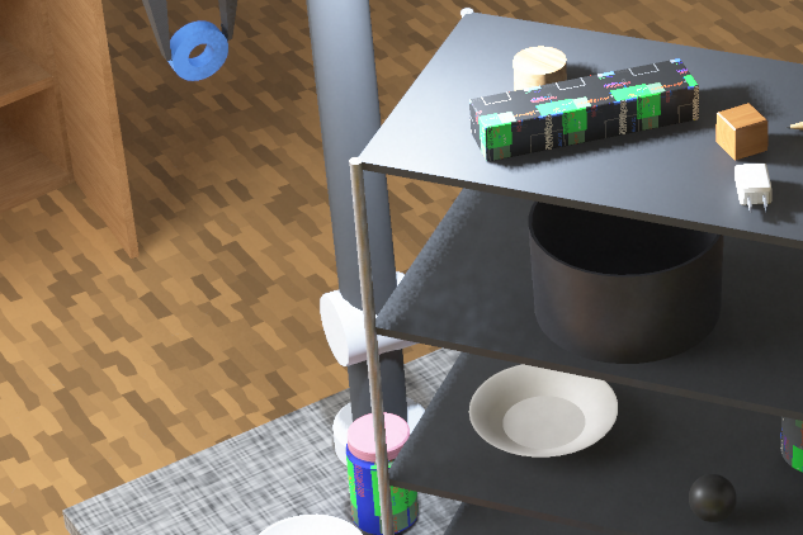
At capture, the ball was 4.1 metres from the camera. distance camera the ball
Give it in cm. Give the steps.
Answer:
Depth: about 410.0 cm, as given
So the depth is 410.0 cm.
